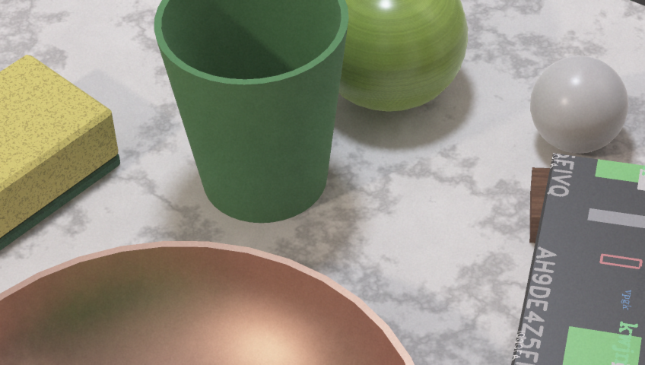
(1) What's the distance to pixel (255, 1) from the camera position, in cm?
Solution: Looks like 72.6 centimeters.
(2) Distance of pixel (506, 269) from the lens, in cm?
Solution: Roughly 71.2 centimeters from the viewpoint.
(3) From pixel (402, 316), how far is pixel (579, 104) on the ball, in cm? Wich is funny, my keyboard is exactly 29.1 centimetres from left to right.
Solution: Looks like 12.1 centimeters.
